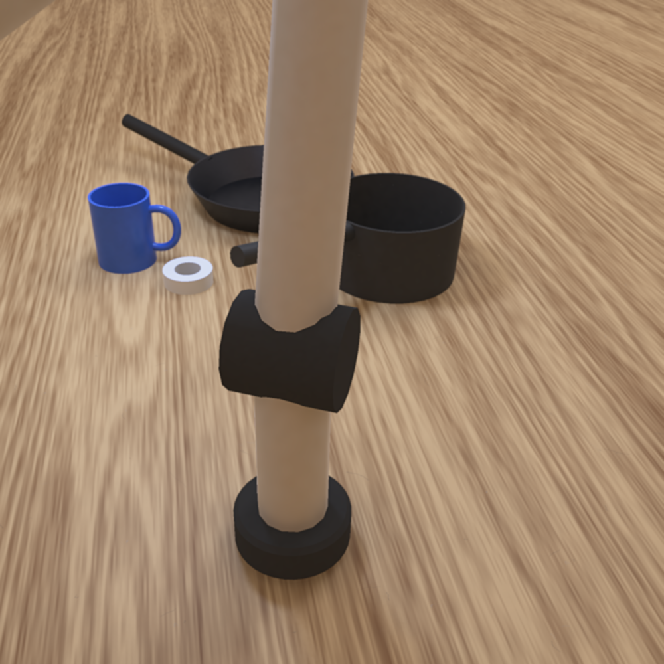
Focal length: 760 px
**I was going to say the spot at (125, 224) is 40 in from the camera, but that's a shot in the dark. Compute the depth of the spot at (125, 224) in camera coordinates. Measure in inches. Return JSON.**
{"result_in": 36}

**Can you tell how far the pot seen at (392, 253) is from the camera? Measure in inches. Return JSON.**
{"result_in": 34}

